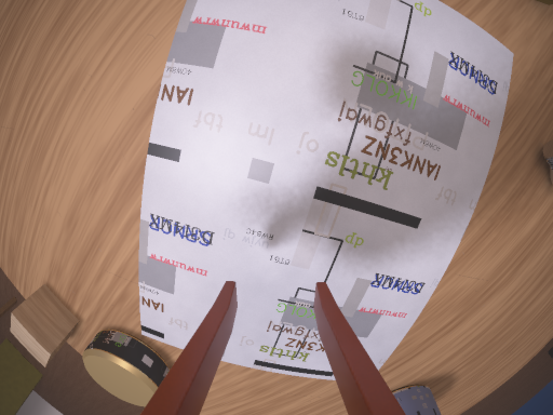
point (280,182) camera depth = 14 cm
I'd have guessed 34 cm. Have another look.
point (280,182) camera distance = 14 cm
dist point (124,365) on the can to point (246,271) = 13 cm
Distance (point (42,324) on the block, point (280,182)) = 25 cm
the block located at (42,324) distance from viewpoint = 15 cm
